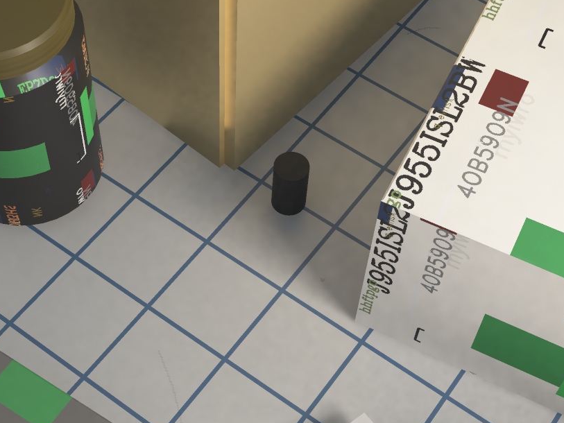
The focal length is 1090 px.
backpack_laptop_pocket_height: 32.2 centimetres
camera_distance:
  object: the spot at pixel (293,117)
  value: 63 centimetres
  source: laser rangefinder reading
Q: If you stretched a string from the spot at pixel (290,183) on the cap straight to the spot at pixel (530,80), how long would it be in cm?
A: 13.4 centimetres
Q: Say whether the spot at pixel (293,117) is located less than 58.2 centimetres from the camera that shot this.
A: no
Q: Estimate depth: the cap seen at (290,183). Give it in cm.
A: 56.6 centimetres
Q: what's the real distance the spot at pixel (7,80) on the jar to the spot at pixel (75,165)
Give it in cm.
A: 7.9 centimetres
